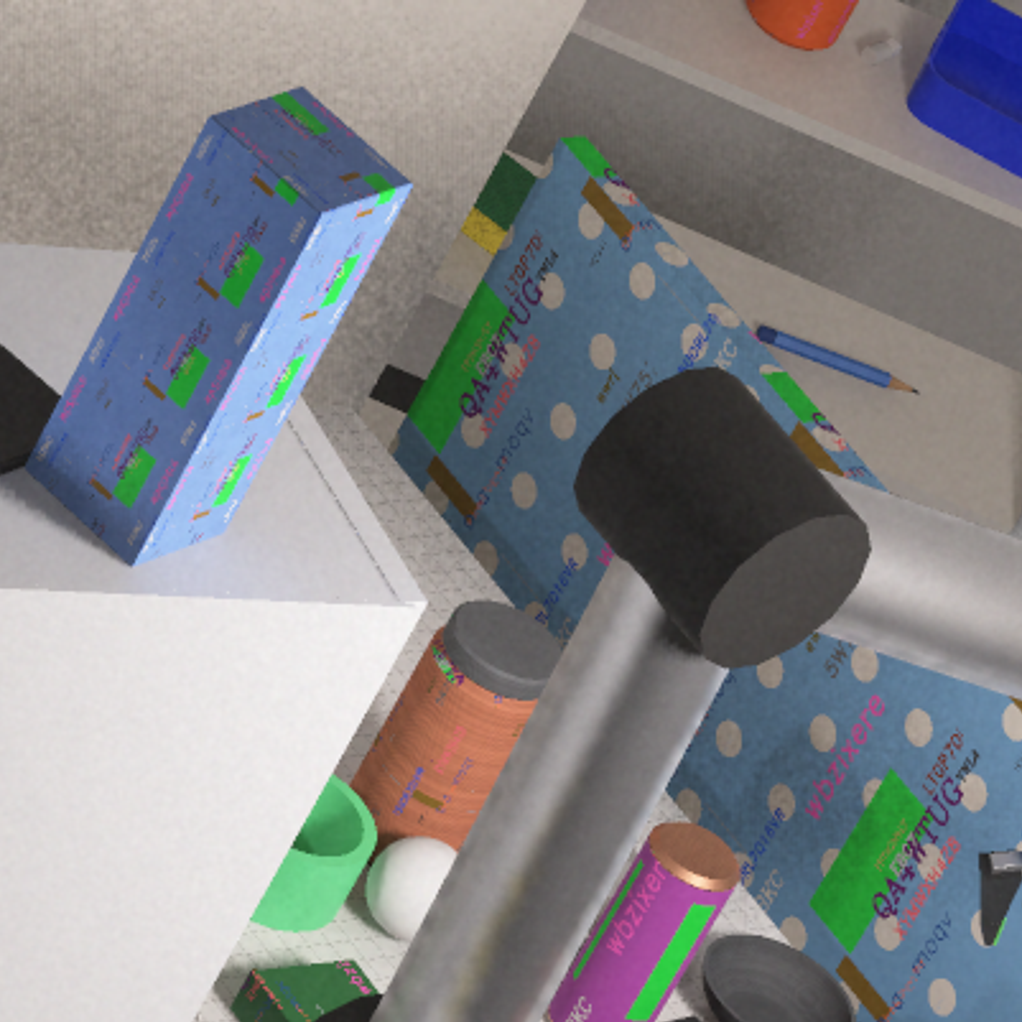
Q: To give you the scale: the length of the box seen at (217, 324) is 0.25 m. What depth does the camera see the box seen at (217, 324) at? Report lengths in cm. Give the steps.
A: Real span = 25.0 cm (given)
Opposite edges: (100, 538), (331, 113)
Apparent span = sqrt((331 - 100)^2 + (538 - 113)^2) = 484 px
Focal length: about 10110 px
Distance = focal length * real span / apparent span = 10110 * 25.0 / 484 = 522.2 cm
